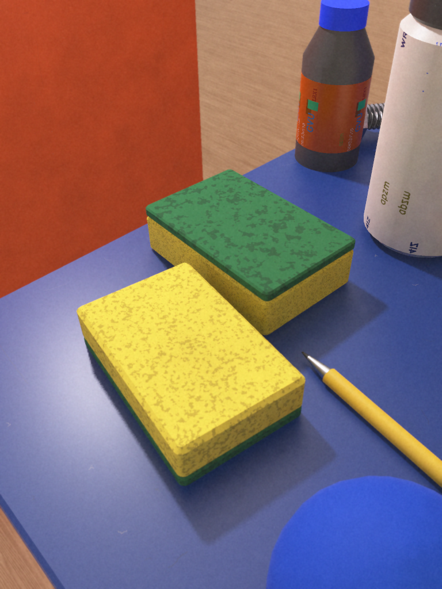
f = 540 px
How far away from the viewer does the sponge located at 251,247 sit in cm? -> 27.9
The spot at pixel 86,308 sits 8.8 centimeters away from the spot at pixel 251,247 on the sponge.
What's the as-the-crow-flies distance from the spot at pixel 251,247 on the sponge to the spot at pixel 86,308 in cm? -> 8.8
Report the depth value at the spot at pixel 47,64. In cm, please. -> 61.9
